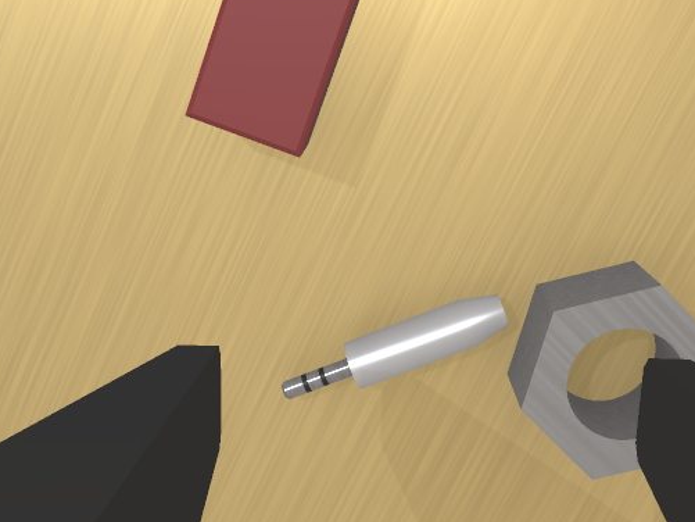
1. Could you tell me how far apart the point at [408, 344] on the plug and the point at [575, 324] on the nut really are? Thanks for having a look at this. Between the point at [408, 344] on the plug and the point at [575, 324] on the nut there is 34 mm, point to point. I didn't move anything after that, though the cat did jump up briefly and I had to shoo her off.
34 mm
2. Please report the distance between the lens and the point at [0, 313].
195 mm
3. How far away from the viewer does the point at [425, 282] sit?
191 mm
